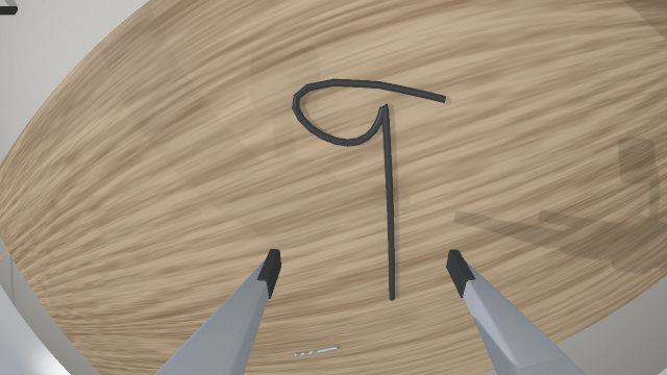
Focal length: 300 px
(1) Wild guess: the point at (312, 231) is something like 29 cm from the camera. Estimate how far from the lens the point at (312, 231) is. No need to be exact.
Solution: I'd say 27 cm.
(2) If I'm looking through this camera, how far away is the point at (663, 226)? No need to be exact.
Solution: Estimated at 24 cm.
